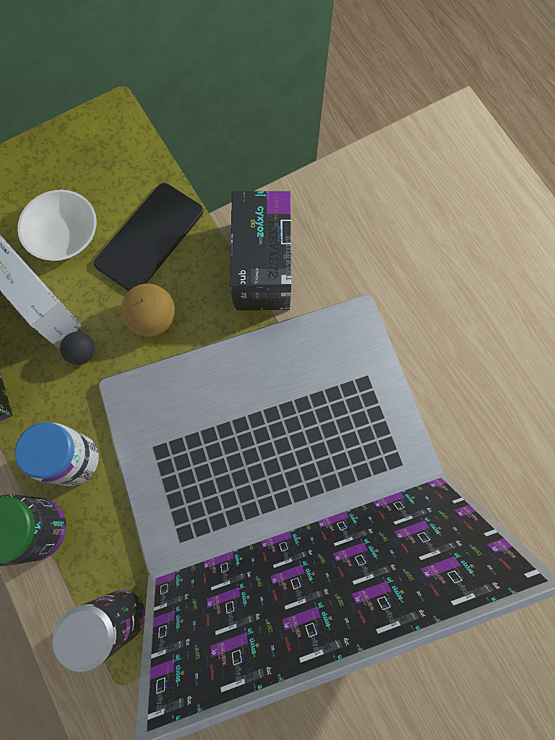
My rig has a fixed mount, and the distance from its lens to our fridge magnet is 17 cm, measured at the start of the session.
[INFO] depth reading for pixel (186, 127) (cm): 113.7
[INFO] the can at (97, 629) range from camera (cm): 50.1
